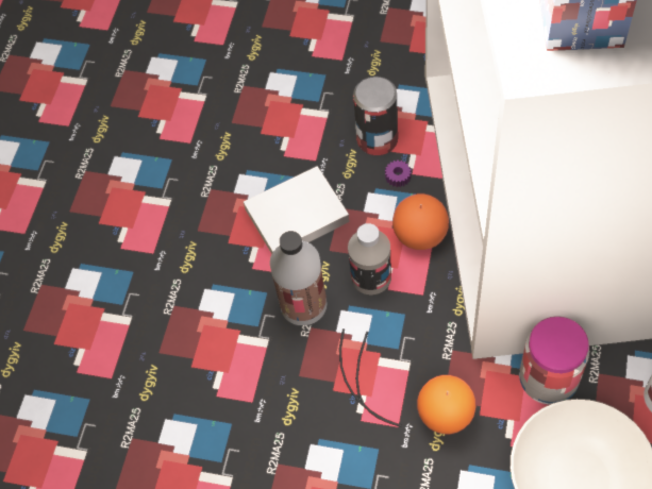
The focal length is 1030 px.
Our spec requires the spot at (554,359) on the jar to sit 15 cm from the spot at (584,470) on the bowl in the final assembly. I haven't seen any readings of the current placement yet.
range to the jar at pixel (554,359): 132 cm
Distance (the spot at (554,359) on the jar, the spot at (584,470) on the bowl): 17 cm
